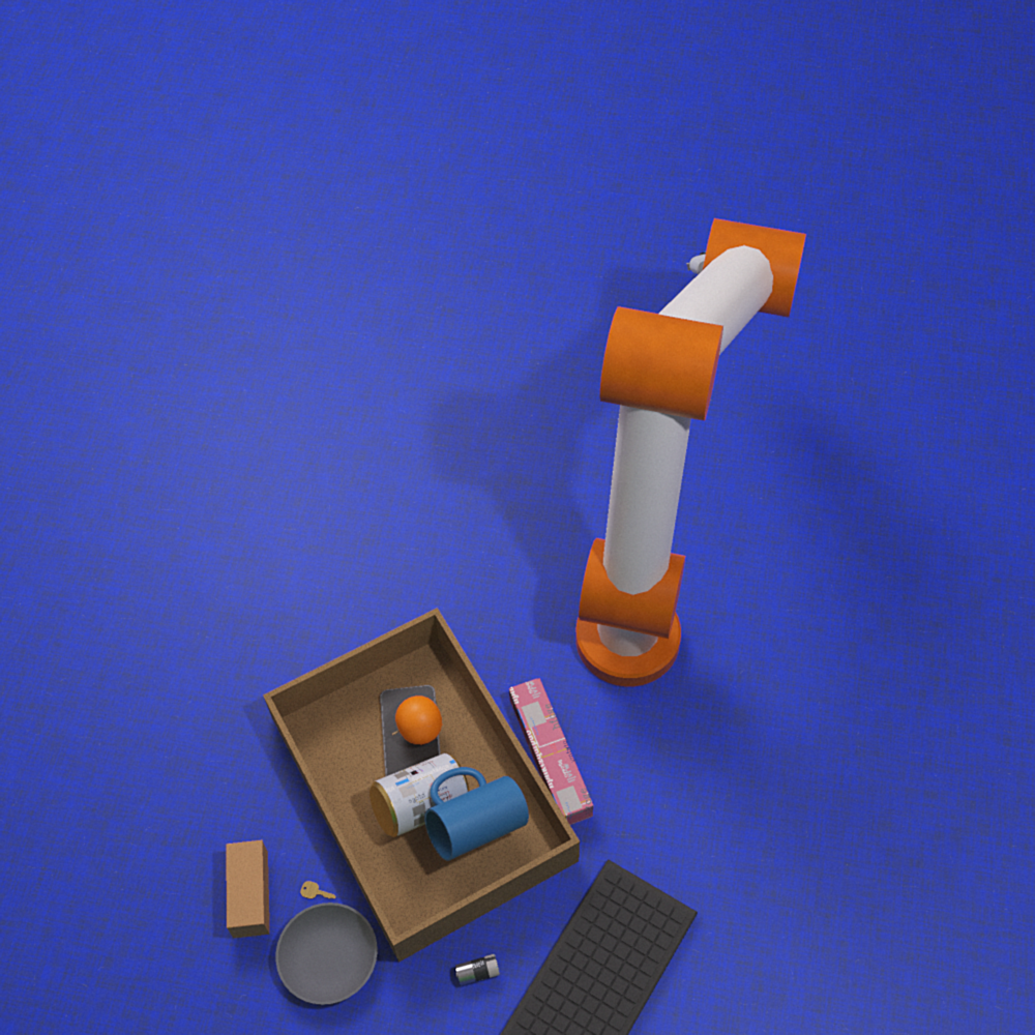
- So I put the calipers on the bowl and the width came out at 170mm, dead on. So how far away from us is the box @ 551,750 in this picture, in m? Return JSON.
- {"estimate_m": 2.75}
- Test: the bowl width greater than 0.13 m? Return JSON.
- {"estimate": true}
